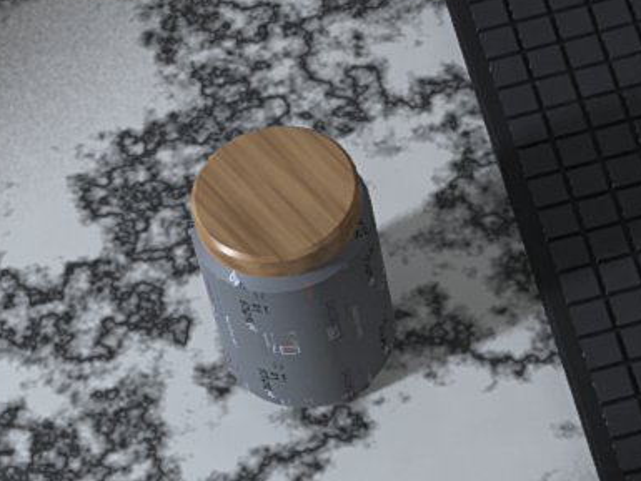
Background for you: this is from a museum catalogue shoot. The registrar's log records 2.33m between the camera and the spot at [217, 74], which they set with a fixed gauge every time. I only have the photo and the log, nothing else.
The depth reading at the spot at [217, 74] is 2.33m.
